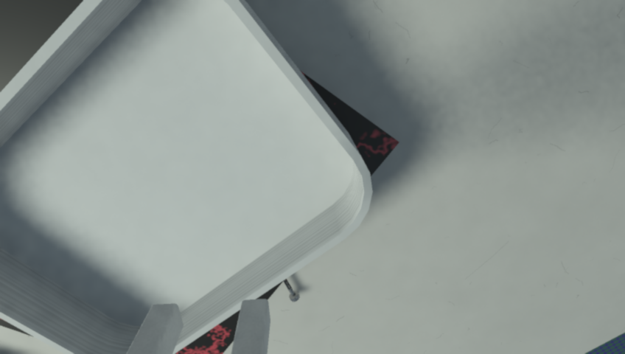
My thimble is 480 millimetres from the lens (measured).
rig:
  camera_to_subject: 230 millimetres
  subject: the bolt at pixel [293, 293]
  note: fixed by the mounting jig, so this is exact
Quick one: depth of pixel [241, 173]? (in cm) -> Roughly 19.1 cm.
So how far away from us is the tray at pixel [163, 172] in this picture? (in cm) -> Roughly 18.8 cm.
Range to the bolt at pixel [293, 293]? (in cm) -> 23 cm.
